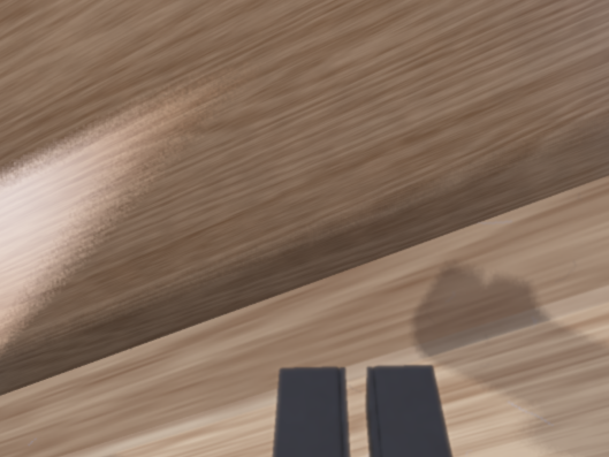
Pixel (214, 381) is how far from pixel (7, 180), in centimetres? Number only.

92.5

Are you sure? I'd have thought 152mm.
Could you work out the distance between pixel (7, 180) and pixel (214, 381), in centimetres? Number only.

92.5

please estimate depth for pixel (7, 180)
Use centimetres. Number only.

99.2

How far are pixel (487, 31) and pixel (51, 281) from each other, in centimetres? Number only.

75

